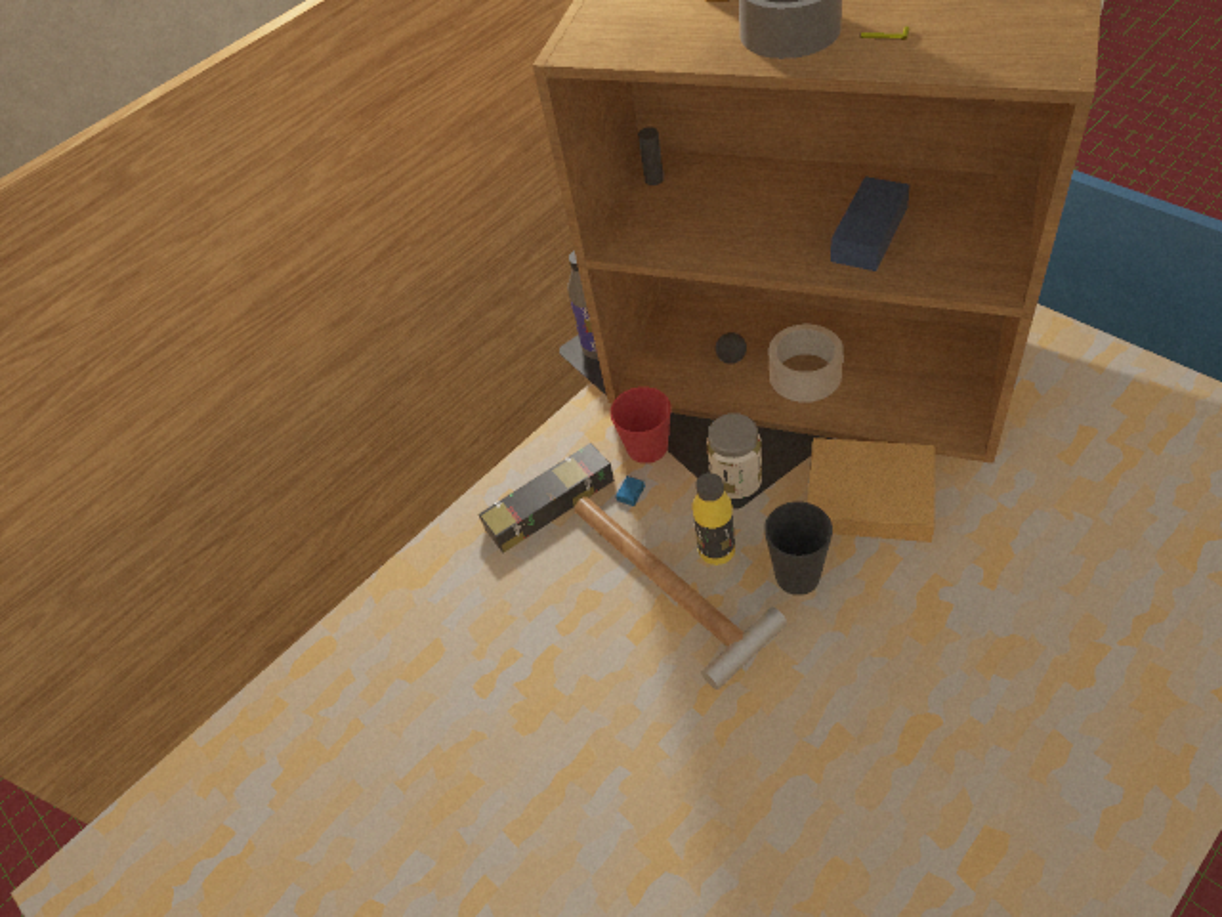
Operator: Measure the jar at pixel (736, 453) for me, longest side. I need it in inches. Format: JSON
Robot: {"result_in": 4.2}
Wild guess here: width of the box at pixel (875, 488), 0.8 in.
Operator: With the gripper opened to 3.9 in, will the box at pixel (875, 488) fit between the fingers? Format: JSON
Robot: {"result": false}
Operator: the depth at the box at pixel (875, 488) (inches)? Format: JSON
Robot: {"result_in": 45.6}
